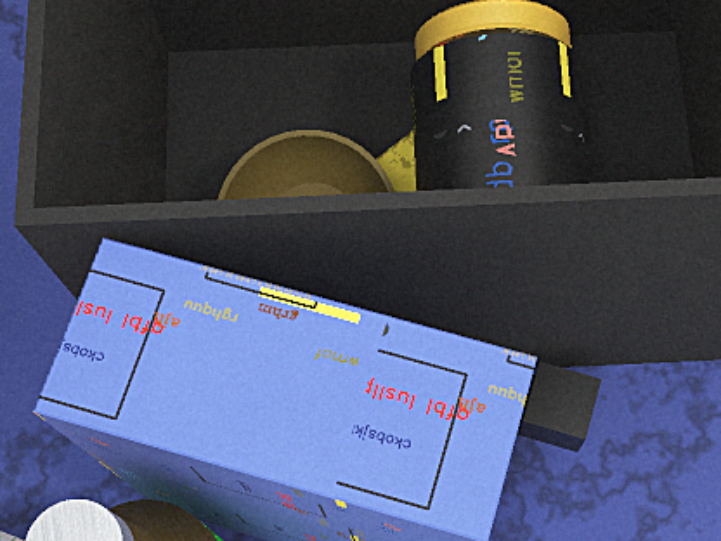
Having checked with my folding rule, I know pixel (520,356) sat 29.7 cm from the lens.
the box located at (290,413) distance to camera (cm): 29.5
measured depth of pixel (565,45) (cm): 41.5
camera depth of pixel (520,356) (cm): 29.7
